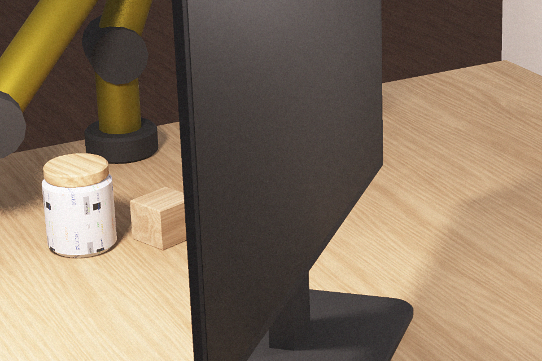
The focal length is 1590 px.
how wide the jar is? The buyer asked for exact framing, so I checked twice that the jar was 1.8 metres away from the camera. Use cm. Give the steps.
Distance = 180.0 cm (as stated)
Endpoints: (44, 208), (113, 202)
Size in the image = sqrt((113 - 44)**2 + (208 - 202)**2) = 69 px
True size = distance * size in the image / focal length = 180.0 * 69 / 1590 = 7.8 cm
